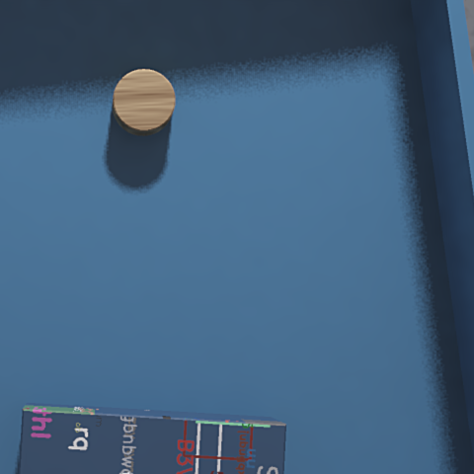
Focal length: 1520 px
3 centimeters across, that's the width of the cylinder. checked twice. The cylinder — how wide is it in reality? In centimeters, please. 3
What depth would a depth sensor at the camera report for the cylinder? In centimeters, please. 73.5
